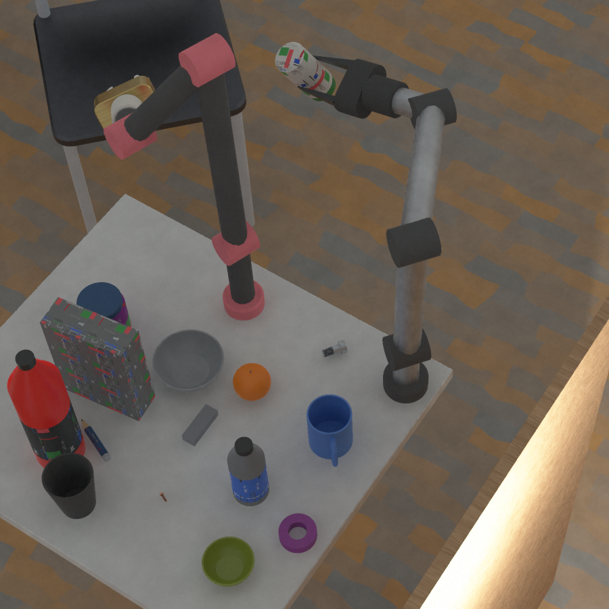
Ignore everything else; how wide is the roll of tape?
0.06 meters

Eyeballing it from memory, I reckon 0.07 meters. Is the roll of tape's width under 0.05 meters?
no

